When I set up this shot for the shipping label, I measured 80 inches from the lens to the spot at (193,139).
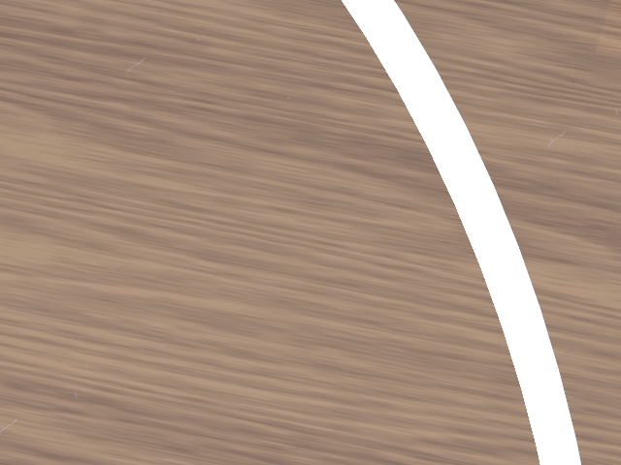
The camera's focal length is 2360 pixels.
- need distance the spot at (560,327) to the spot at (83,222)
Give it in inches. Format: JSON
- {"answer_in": 16.1}
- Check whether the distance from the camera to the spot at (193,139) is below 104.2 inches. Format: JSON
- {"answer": true}
